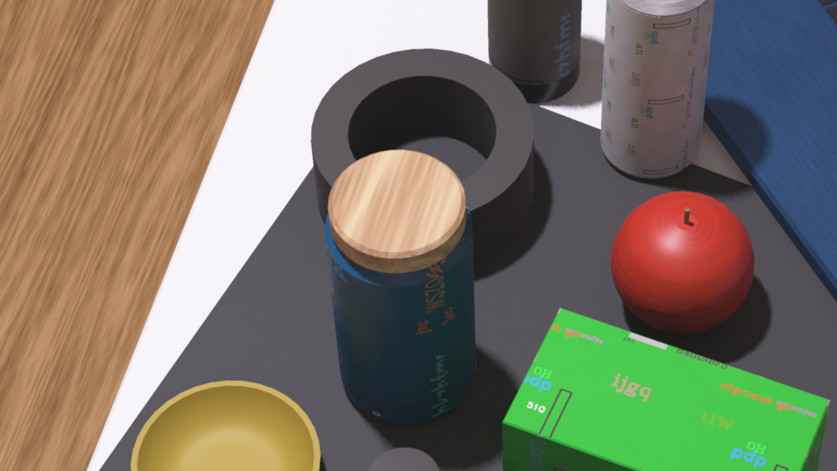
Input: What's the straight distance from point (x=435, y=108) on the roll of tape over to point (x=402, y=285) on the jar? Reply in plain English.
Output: They're about 20.9 centimetres apart.
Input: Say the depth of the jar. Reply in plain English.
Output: 104.1 centimetres, roughly.
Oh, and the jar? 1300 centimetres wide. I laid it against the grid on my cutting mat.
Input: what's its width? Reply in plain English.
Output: It looks closer to 6.6 centimetres, so I'd double-check that 1300 centimetres.
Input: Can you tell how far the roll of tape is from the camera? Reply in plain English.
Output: Close to 123 centimetres.
